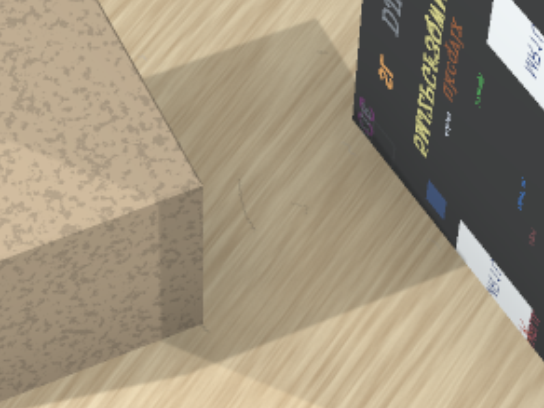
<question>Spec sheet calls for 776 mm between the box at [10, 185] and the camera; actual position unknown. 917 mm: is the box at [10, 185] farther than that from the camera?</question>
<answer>No.</answer>
